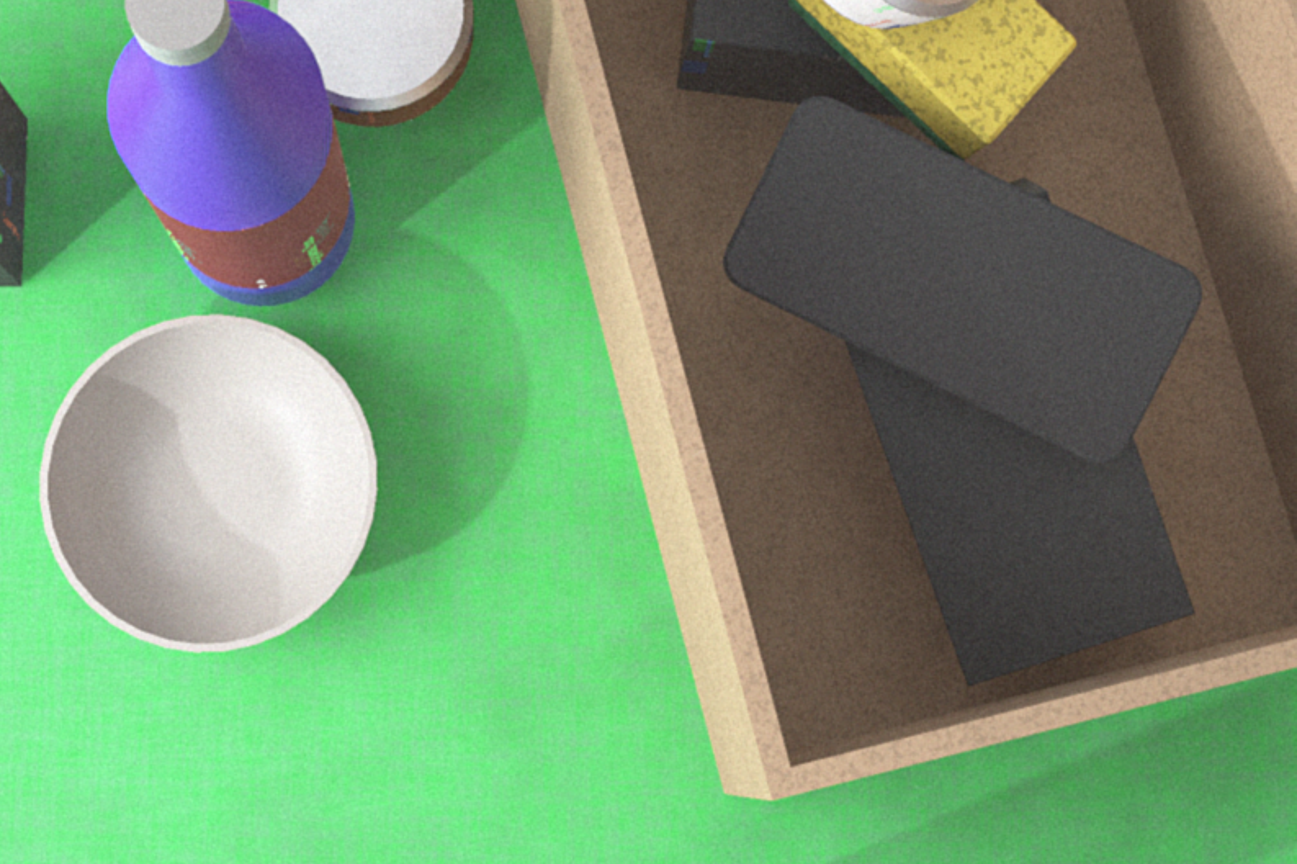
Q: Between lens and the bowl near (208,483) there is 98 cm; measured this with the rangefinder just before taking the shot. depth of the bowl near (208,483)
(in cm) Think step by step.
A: Distance from the camera = 98.0 cm (from the question)
No estimate is needed, so the answer is 98.0 cm.
